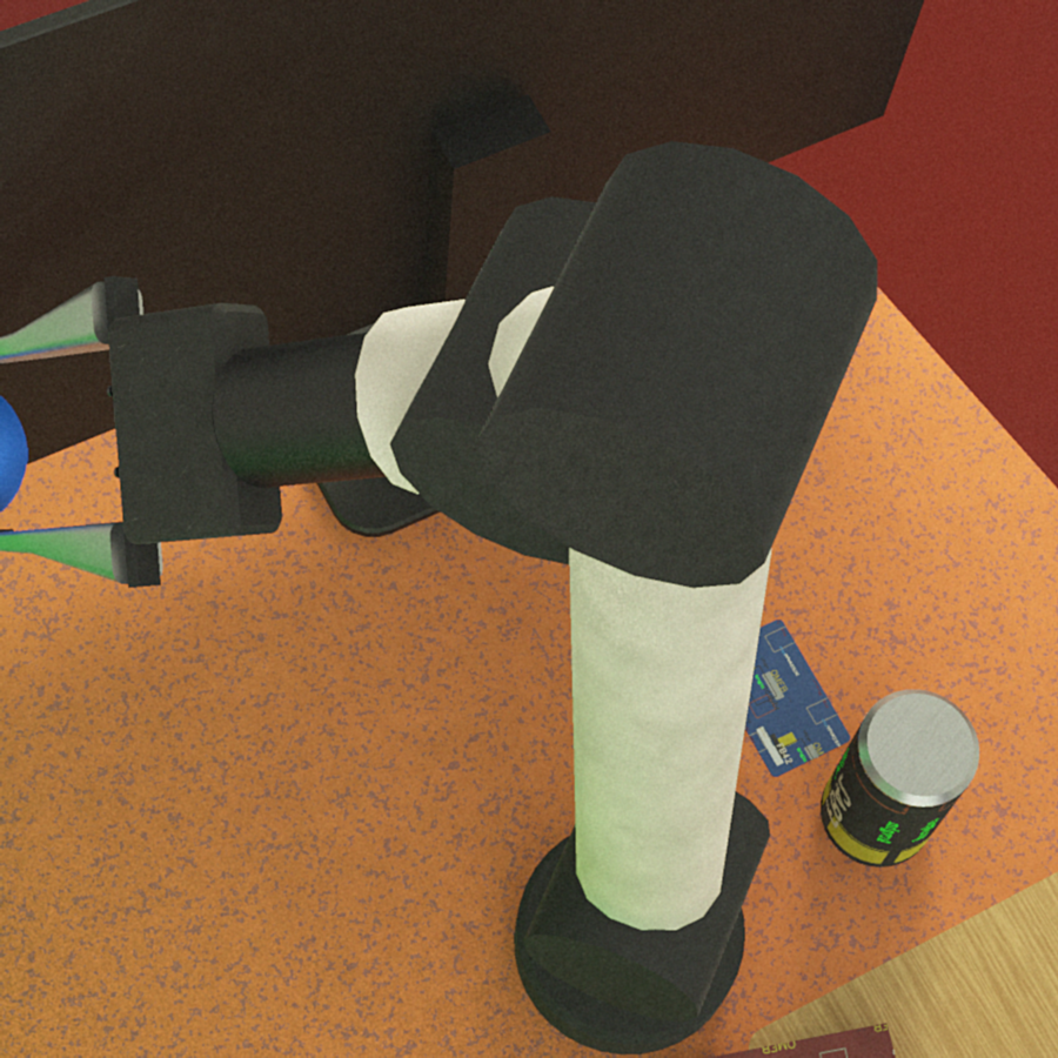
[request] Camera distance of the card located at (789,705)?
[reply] 1371 mm
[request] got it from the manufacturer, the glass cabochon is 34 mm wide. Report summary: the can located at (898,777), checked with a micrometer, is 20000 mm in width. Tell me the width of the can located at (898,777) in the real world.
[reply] I think there's been a mix-up: it looks like 63 mm, not 20000 mm.
